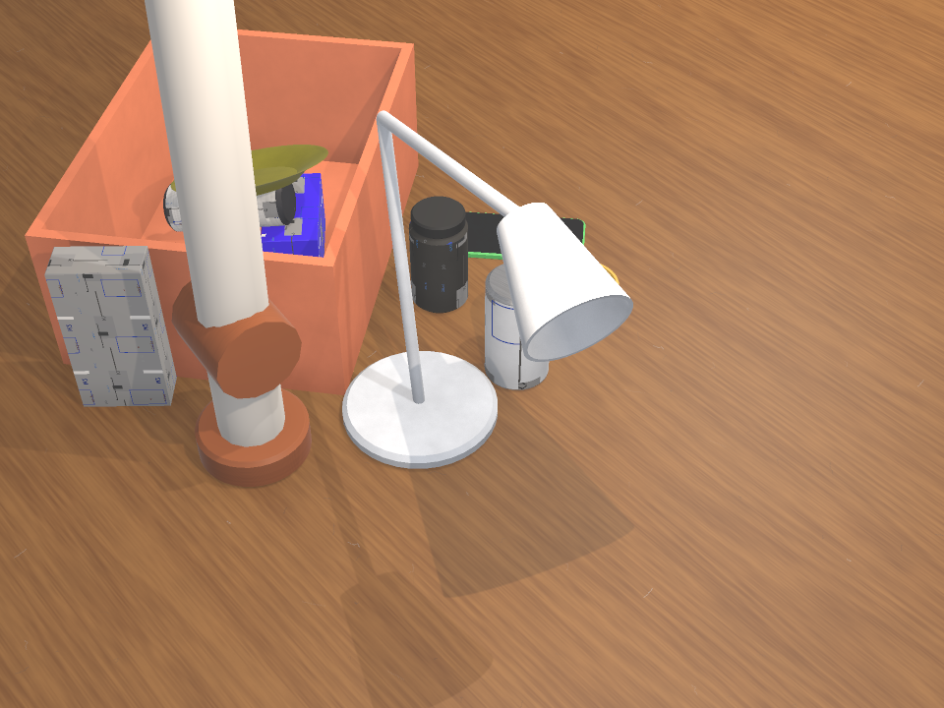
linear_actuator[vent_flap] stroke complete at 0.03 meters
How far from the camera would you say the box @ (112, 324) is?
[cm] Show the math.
True size: about 9.5 cm
Endpoints: (63, 337), (162, 315)
Size in pixels = sqrt((162 - 63)^2 + (337 - 315)^2) = 101 px
Focal length: about 1310 px
Distance = focal length * true size / size in pixels = 1310 * 9.5 / 101 = 123.2 cm
